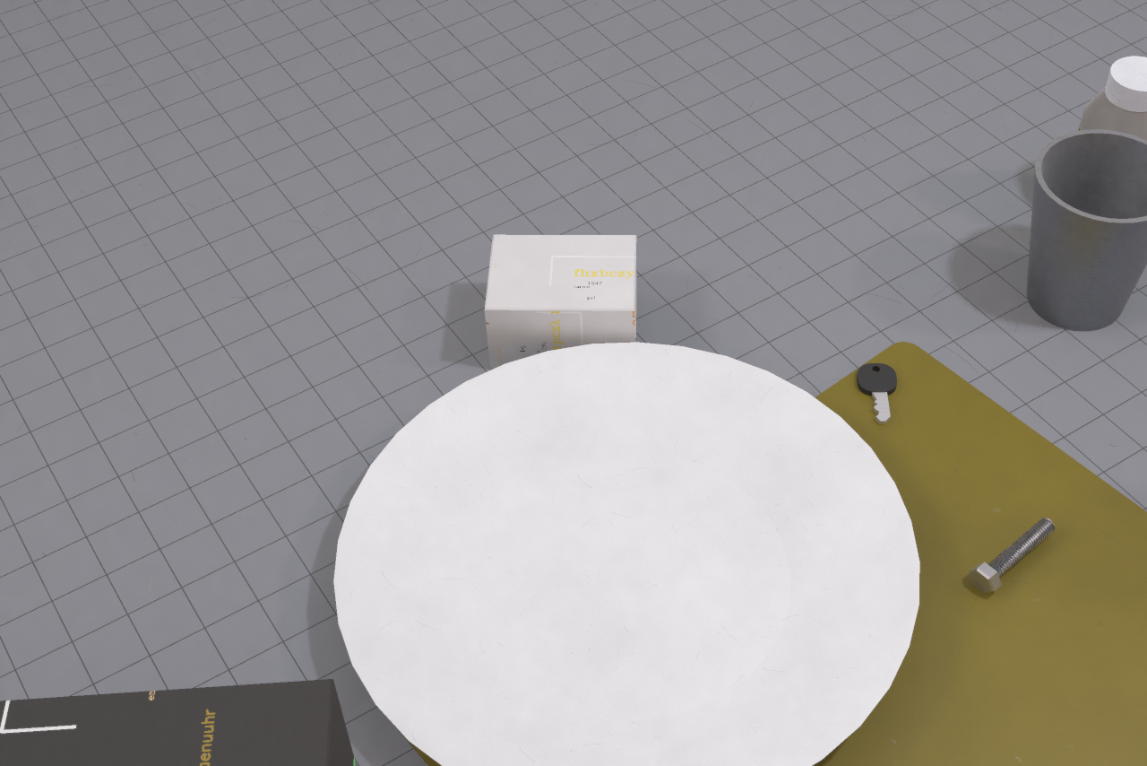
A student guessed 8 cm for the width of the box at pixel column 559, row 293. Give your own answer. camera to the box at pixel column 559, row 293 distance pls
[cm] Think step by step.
Real size ≈ 7.5 cm
Opposite edges: (486, 301), (636, 301)
Size in the image = 636 − 486 = 150 px
Focal length ≈ 1570 px
Distance = focal length × real size ÷ size in the image = 1570 × 7.5 ÷ 150 = 78.5 cm
